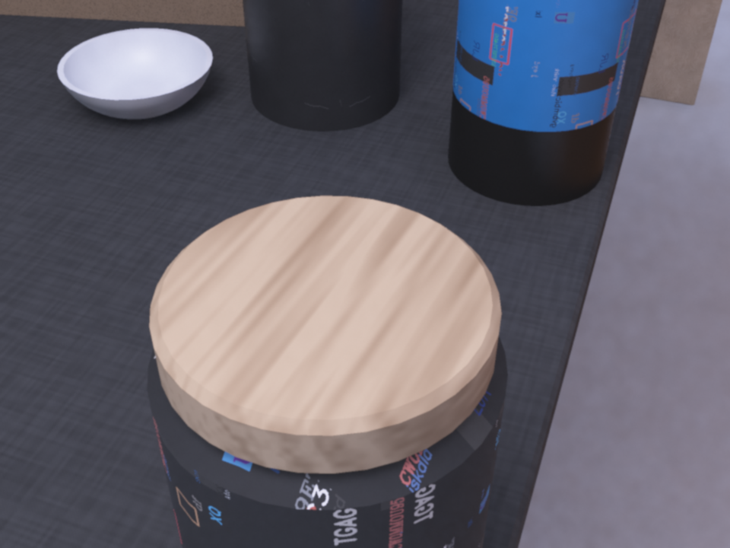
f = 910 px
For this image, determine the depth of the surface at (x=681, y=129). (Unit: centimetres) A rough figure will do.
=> 174 centimetres
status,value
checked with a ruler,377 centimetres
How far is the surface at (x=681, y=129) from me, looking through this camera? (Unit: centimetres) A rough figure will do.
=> 377 centimetres
